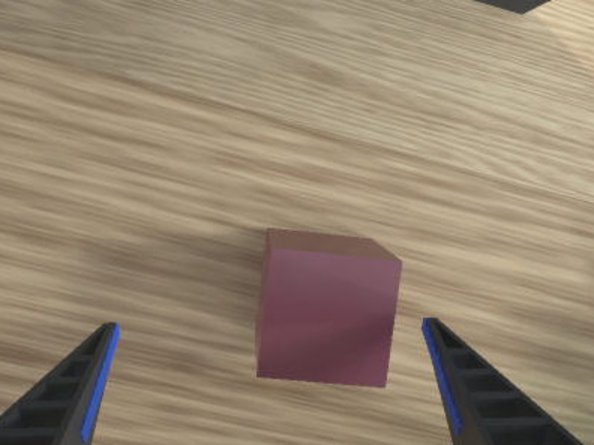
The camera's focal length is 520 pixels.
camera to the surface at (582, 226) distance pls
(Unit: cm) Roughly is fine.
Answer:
approximately 18 cm
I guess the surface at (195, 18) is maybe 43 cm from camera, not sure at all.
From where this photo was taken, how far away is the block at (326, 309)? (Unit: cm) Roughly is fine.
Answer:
approximately 14 cm
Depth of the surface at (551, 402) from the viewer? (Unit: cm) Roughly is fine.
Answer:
approximately 19 cm
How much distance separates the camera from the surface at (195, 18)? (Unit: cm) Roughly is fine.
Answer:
approximately 84 cm
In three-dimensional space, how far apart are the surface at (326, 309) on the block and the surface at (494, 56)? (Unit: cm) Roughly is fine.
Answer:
approximately 88 cm
